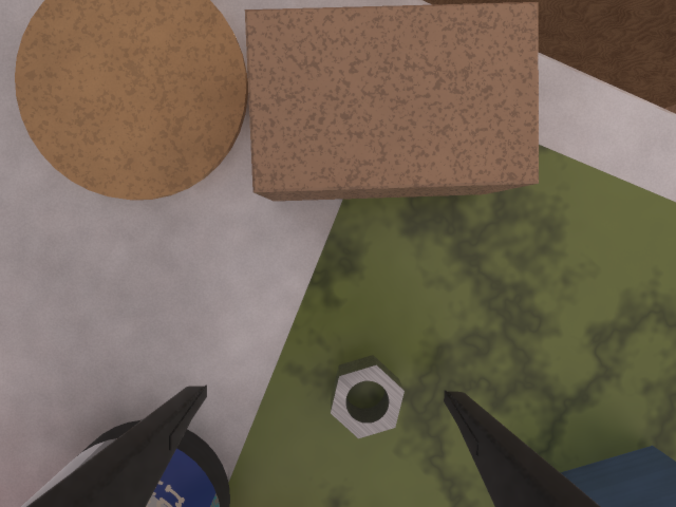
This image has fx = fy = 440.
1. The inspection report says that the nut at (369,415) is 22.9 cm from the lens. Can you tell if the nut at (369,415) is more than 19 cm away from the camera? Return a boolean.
True
